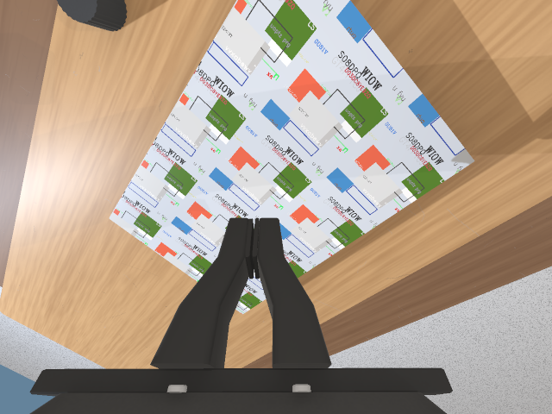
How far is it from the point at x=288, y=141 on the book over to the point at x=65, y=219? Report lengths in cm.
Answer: 26.8
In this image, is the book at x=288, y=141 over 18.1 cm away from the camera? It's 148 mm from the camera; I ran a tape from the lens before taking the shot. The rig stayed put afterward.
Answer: no
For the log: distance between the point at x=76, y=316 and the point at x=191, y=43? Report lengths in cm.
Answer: 41.7
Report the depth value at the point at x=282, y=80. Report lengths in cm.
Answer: 13.2
